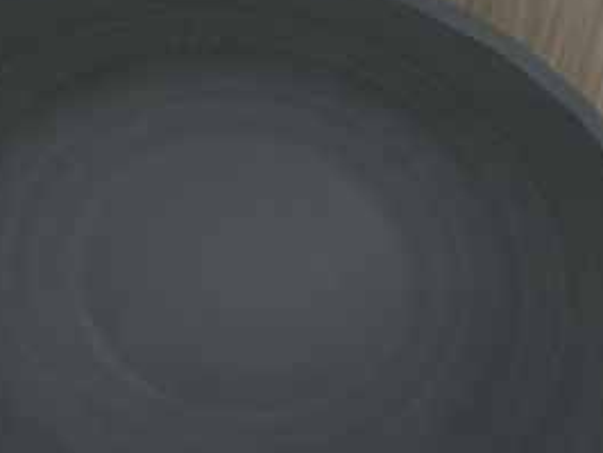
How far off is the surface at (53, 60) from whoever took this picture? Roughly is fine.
About 7 inches
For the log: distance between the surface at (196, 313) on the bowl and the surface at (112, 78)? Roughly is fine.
About 3 inches
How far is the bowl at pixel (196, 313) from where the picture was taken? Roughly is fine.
About 9 inches
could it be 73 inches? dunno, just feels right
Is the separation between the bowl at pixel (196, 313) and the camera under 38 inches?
Yes
